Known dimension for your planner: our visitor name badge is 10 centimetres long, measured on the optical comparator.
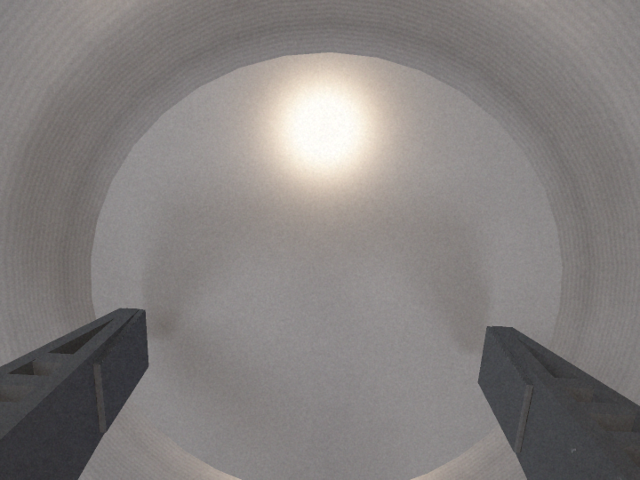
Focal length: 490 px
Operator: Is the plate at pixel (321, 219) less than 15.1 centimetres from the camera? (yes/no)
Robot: Yes
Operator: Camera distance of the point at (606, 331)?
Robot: Relative to the camera, the point at (606, 331) sits at a depth of 12.3 centimetres.
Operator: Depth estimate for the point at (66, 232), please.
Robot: The distance from the camera to the point at (66, 232) is 11.9 centimetres.
